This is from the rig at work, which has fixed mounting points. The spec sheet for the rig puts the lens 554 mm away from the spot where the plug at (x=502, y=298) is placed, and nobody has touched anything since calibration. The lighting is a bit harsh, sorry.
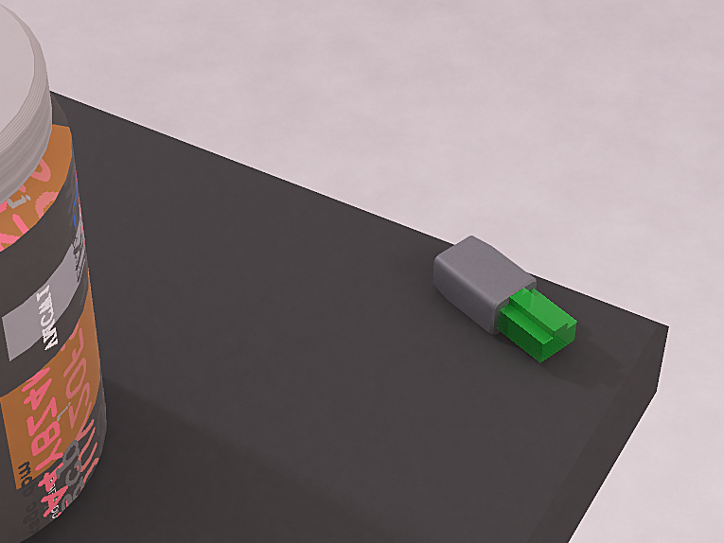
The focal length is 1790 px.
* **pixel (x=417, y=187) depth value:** 2188 mm
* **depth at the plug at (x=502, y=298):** 554 mm
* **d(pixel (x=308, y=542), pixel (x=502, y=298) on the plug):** 102 mm
